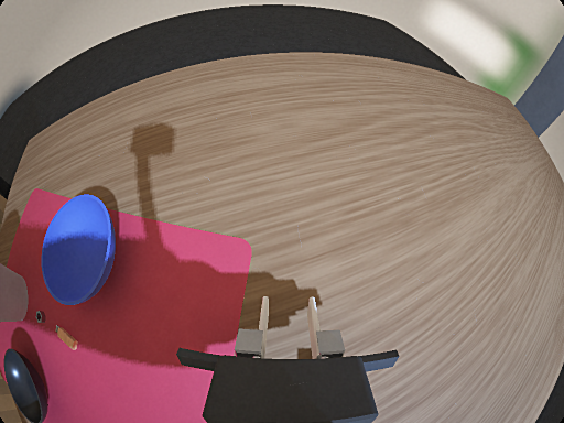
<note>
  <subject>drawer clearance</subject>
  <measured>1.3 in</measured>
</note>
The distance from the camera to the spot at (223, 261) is 6.6 in.
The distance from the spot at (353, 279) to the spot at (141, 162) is 9.7 in.
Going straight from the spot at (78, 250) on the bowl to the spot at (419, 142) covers 17.4 in.
